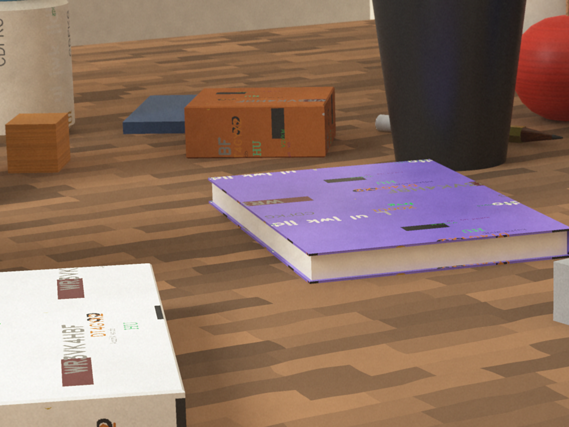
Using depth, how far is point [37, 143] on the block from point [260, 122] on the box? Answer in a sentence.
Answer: Taking depth into account, point [37, 143] on the block and point [260, 122] on the box are 0.12m apart.
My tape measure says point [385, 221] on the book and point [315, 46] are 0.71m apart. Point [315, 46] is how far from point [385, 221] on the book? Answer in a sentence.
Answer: The straight-line distance between point [385, 221] on the book and point [315, 46] is 0.71m.
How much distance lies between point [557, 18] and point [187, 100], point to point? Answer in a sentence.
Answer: A straight line from point [557, 18] to point [187, 100] would be 0.25m long.
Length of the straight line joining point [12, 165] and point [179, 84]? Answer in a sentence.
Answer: A string stretched from point [12, 165] to point [179, 84] would measure 0.32m.
